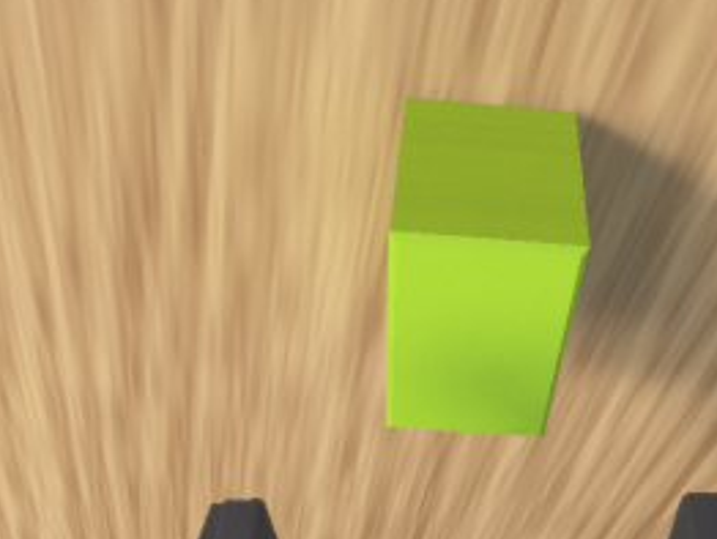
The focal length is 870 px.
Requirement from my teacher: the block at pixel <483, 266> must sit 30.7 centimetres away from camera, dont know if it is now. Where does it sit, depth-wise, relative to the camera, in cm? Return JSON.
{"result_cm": 16.1}
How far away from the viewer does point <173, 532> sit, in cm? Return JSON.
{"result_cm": 32.2}
